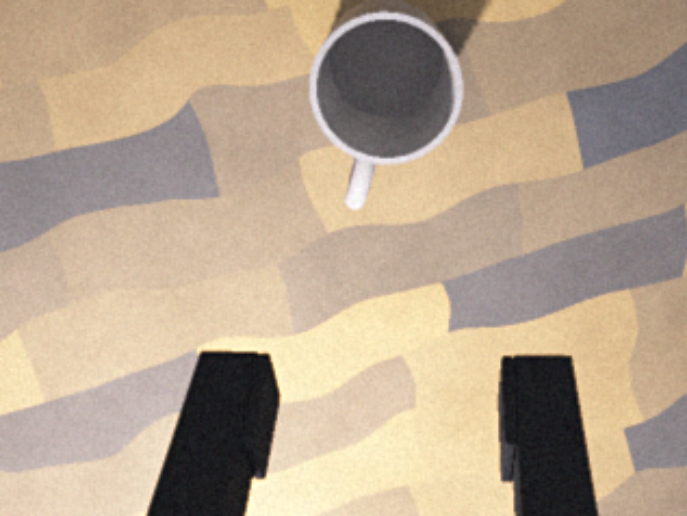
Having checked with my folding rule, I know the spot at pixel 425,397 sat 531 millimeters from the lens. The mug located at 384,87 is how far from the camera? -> 452 millimeters
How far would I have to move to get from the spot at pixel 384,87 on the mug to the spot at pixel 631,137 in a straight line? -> 152 millimeters
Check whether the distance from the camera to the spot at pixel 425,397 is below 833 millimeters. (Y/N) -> Y
